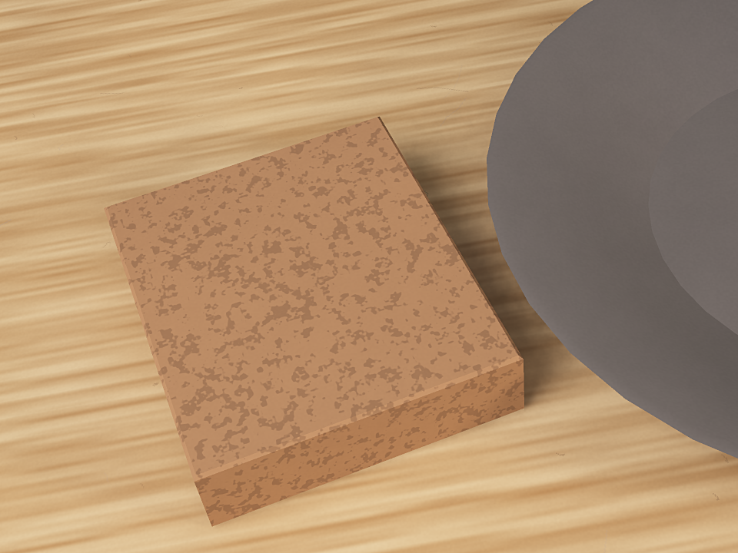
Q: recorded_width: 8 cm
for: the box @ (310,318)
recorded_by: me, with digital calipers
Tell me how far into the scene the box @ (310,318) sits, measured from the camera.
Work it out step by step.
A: Real span ≈ 8.0 cm (as stated)
Edges: (157, 367), (466, 264)
Apparent span = √((466 - 157)² + (367 - 264)²) = 326 px
Focal length ≈ 1250 px
Distance = focal length · real span / apparent span = 1250 · 8.0 / 326 = 30.7 cm
